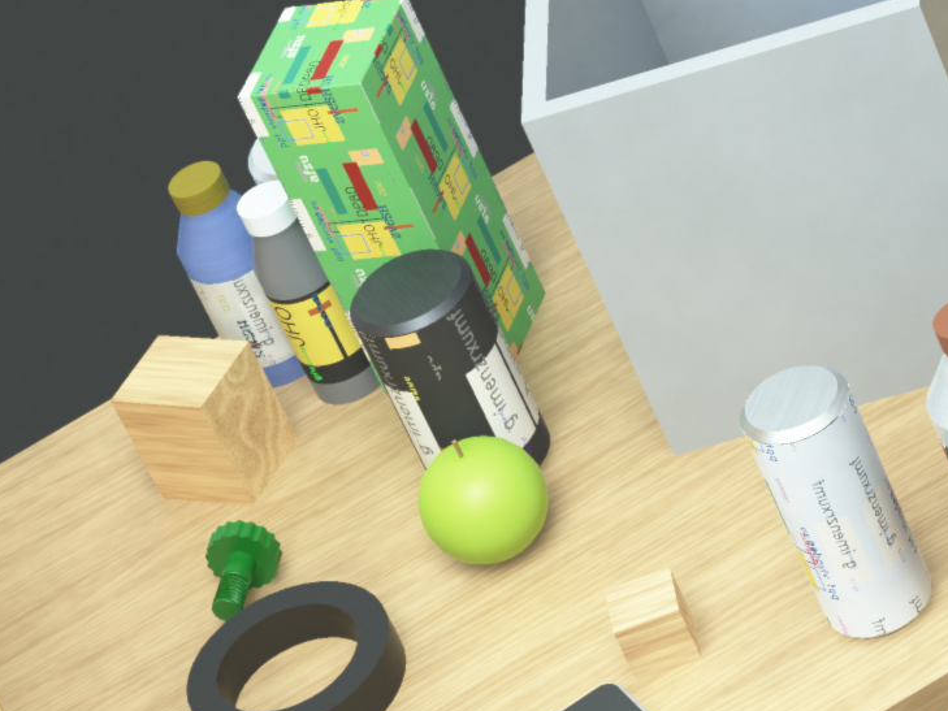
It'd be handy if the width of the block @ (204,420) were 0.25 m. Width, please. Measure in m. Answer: 0.08
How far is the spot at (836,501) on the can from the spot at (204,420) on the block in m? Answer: 0.42
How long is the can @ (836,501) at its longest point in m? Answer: 0.14
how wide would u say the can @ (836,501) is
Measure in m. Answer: 0.05
